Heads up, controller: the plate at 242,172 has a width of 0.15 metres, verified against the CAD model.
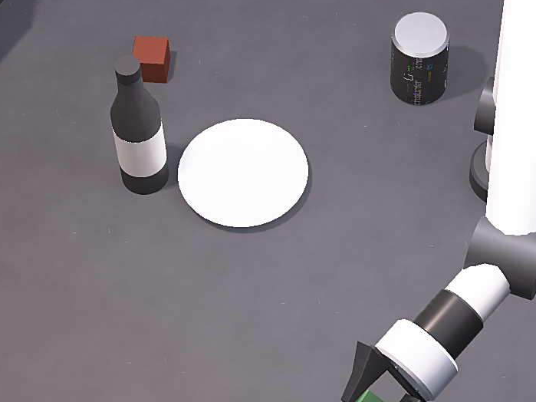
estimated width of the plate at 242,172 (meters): 0.15
